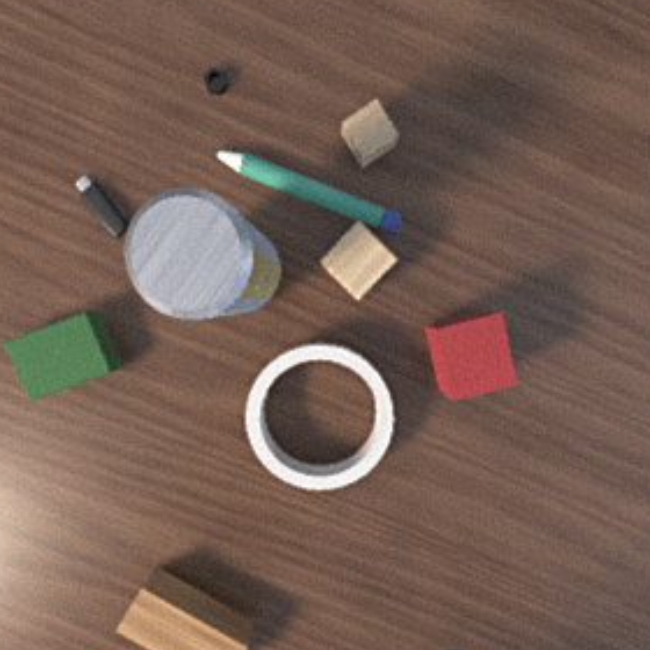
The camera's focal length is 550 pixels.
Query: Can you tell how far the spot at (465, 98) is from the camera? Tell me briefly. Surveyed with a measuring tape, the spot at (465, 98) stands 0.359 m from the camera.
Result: 0.359 m, as you mentioned.
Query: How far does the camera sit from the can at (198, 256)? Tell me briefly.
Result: The depth is 0.23 m.
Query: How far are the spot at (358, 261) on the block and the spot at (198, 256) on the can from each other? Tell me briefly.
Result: It comes to 0.124 m.
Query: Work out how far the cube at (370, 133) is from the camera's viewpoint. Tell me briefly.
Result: 0.337 m.
